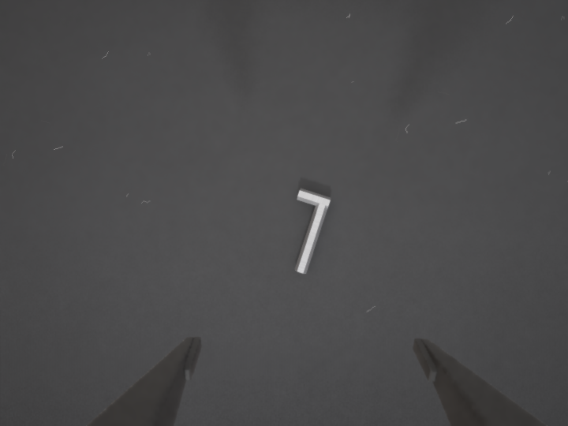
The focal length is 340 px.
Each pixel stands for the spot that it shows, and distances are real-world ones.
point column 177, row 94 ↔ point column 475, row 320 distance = 23 cm
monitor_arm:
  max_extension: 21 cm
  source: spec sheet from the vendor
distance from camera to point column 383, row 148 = 21 cm
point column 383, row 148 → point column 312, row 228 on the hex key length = 7 cm
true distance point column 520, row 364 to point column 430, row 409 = 6 cm
